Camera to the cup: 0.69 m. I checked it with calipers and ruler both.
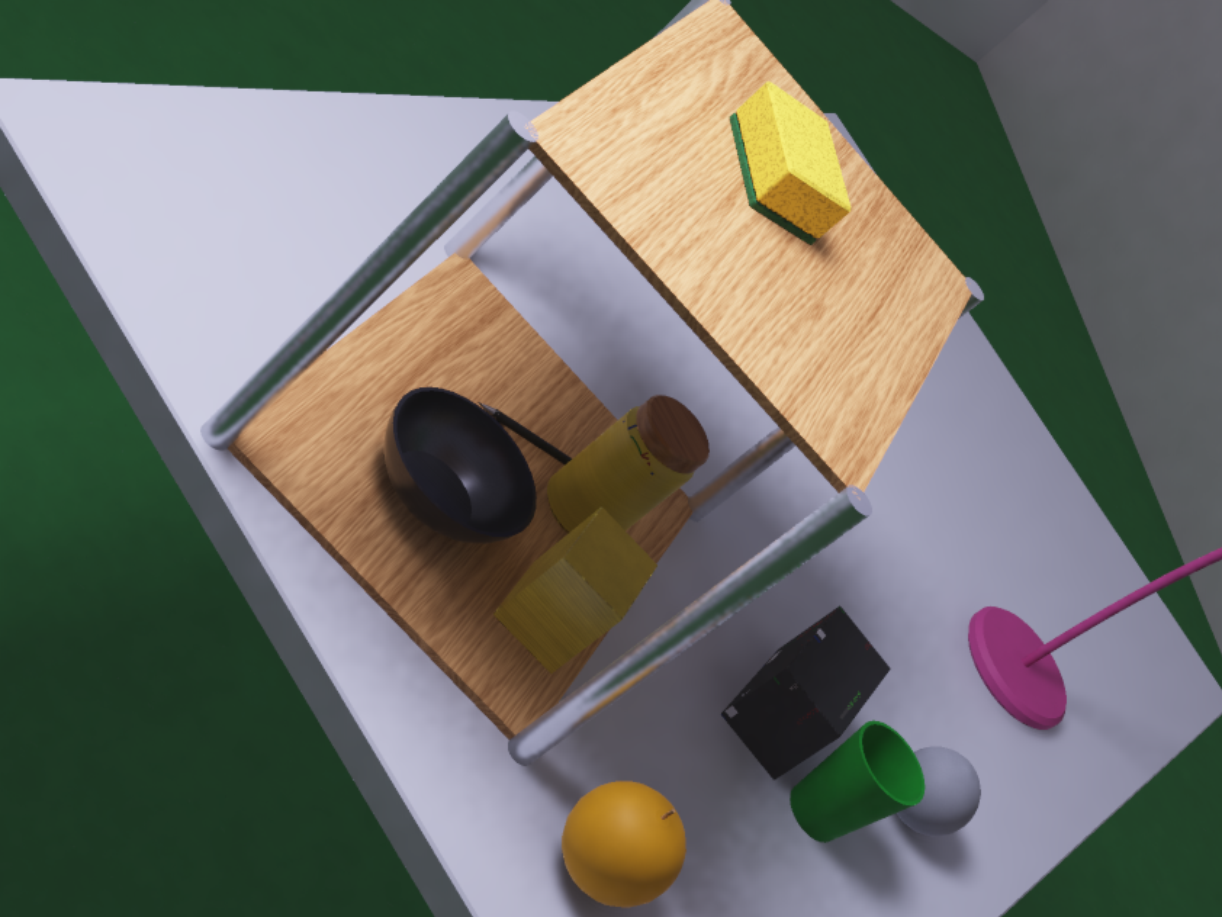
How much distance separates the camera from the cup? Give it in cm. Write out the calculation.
Depth = 69.0 cm (from the question)
So the depth is 69.0 cm.
